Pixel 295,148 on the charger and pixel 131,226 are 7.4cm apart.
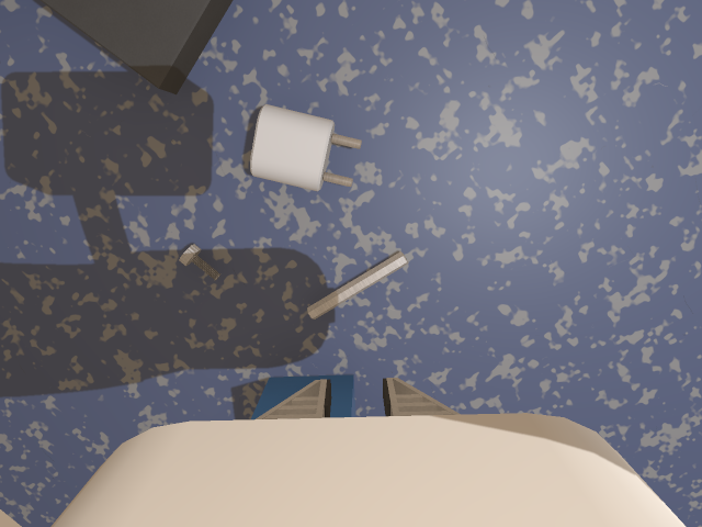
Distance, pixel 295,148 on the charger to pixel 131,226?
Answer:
I get 7.4cm.
